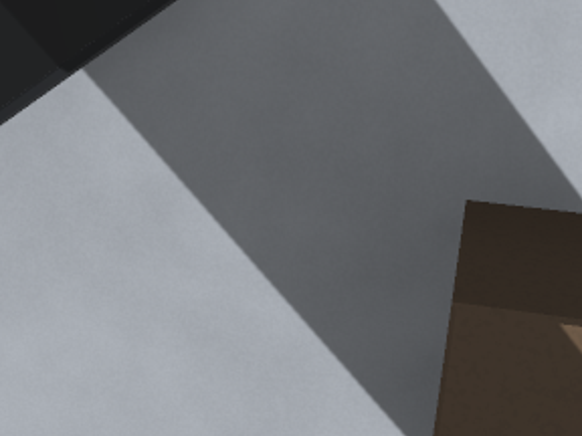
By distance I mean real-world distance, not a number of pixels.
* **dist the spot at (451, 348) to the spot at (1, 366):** 134 millimetres.
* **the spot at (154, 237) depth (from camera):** 204 millimetres.
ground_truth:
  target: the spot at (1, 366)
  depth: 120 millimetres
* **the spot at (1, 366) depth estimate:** 120 millimetres.
